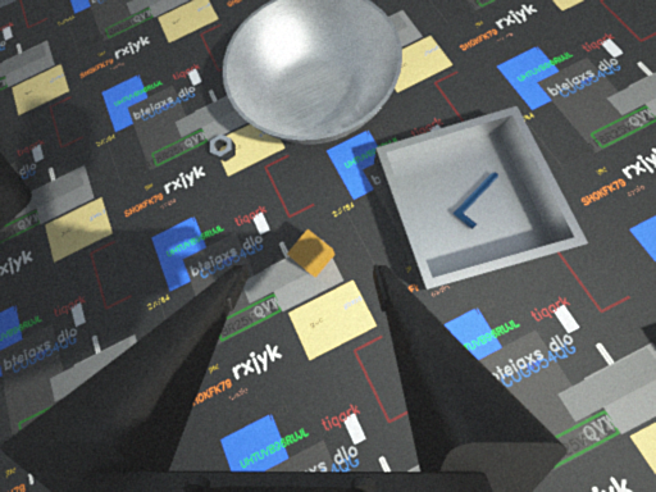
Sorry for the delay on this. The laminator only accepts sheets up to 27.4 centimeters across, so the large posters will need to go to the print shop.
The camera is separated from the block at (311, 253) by 19.1 centimeters.
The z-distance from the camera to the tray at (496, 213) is 20.6 centimeters.
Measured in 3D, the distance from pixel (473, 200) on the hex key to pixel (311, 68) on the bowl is 19 centimeters.
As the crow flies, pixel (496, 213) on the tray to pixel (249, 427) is 24.9 centimeters.
